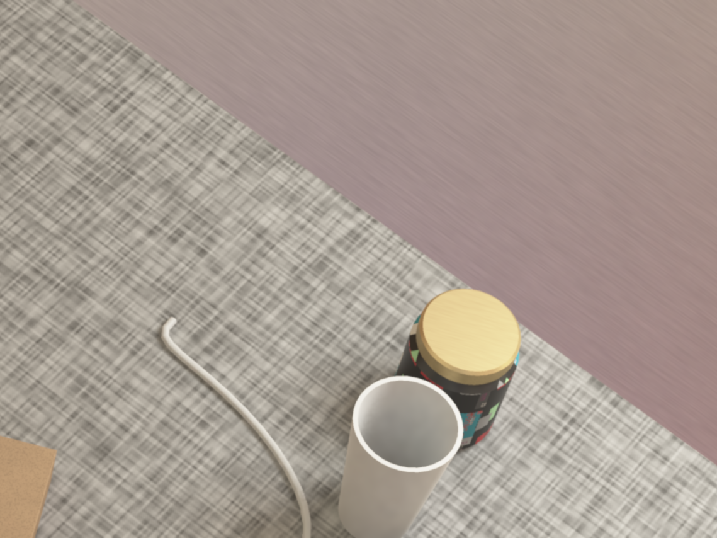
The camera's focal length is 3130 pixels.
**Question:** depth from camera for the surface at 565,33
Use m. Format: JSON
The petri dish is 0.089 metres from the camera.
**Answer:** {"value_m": 3.49}

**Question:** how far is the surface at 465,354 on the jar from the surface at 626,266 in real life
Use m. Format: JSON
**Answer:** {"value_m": 1.31}

